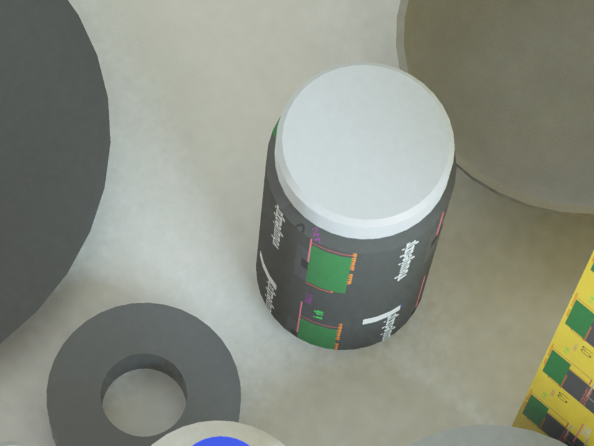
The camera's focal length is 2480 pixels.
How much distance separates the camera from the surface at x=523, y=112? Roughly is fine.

Its depth is about 98 cm.

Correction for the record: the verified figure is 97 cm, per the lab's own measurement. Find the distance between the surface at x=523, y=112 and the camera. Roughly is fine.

Depth: 97 cm.

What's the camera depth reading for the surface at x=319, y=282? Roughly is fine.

The depth is 87 cm.

